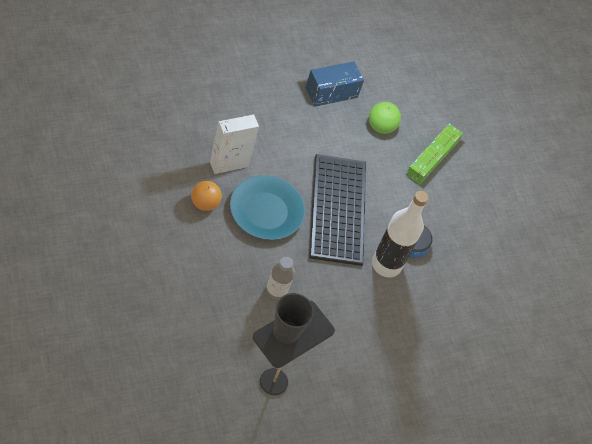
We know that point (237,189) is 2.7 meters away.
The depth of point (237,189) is 2.7 meters.
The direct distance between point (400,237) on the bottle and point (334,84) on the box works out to 0.5 meters.
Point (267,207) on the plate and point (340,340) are 0.4 meters apart.
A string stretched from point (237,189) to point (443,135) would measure 0.6 meters.
